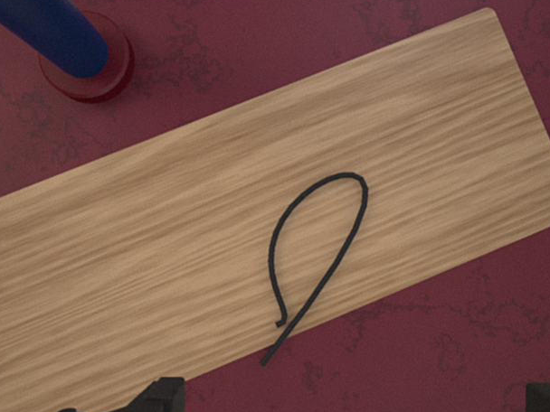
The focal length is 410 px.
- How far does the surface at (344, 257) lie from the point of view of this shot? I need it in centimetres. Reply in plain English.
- About 42.3 centimetres from the camera.
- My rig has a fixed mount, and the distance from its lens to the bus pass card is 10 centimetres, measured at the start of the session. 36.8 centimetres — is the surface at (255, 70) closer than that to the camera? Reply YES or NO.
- NO
